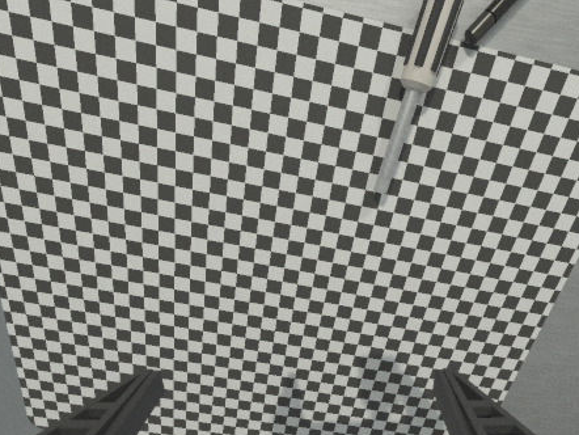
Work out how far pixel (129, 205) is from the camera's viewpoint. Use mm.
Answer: Its depth is about 234 millimeters.
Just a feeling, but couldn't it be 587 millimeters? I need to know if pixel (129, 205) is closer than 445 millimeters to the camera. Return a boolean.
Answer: true
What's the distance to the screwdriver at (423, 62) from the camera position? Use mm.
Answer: That's 163 millimeters.
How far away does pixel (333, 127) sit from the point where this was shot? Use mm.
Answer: It's about 198 millimeters away.
